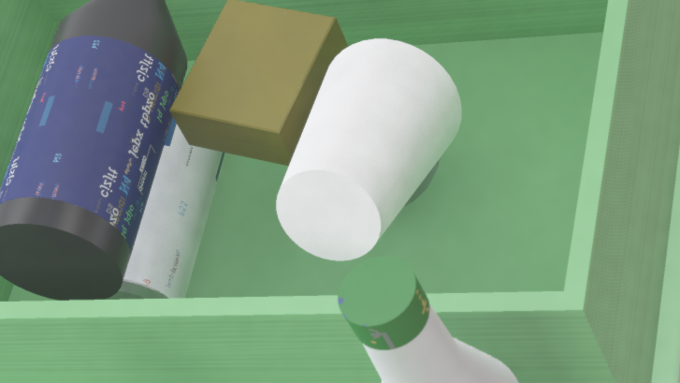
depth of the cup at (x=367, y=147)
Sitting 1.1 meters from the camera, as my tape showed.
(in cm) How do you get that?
Distance from the camera = 110.0 cm (your figure)
No estimate is needed, so the answer is 110.0 cm.
